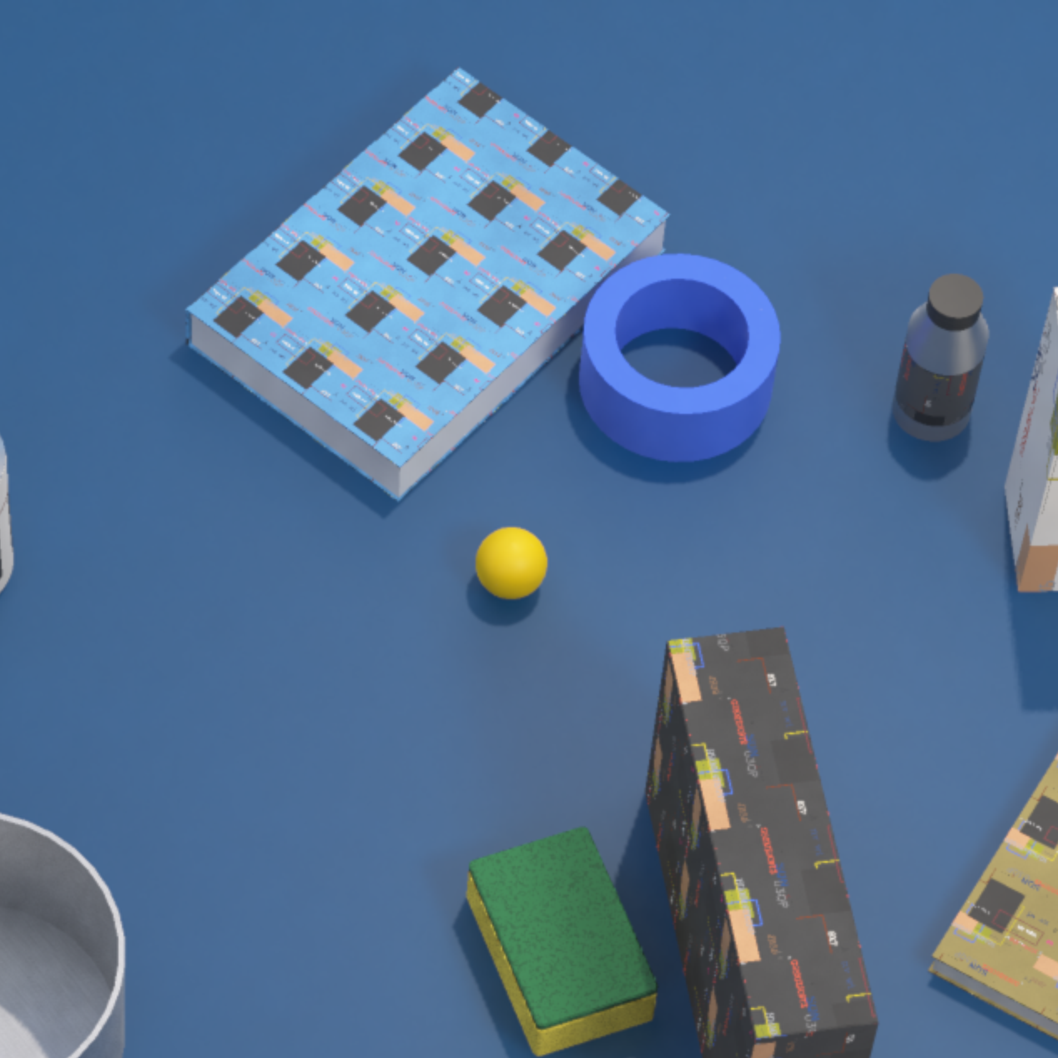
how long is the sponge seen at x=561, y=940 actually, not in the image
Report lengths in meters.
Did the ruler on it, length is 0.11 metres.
0.11 metres, as you mentioned.
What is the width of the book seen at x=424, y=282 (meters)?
0.17 metres wide.
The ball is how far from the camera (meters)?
2.53 metres from the camera.
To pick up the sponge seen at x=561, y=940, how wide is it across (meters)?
0.07 metres wide.
